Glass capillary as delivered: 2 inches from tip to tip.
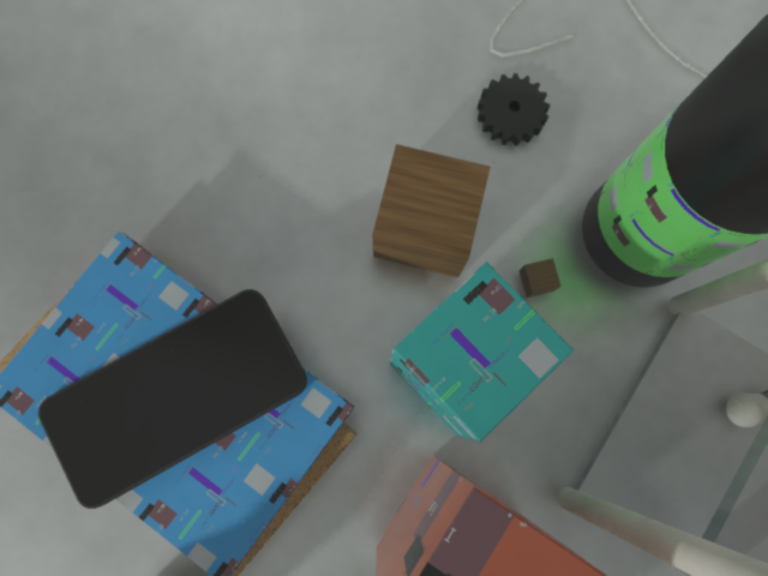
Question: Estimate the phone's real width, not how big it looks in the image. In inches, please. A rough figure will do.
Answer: Looks like 3 inches.

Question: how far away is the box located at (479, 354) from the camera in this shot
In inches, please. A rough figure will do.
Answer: I'd say 15 inches.

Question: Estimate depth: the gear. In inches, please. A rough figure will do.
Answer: Approximately 21 inches.

